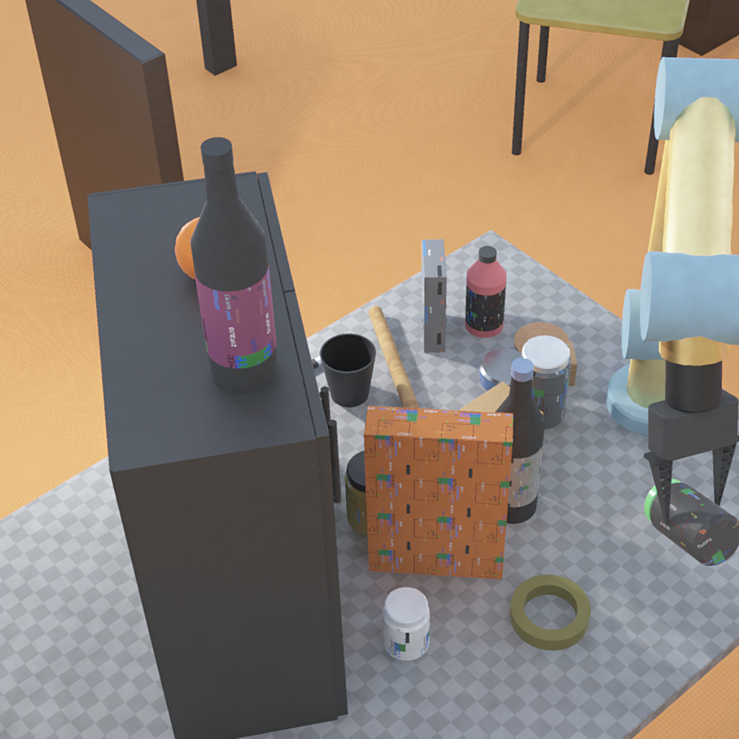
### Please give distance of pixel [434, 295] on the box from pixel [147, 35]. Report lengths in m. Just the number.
2.53

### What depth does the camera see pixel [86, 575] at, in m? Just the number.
2.02

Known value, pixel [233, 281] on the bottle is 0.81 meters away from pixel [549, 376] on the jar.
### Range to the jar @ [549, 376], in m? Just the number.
2

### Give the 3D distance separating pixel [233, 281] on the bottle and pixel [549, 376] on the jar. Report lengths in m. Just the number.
0.81

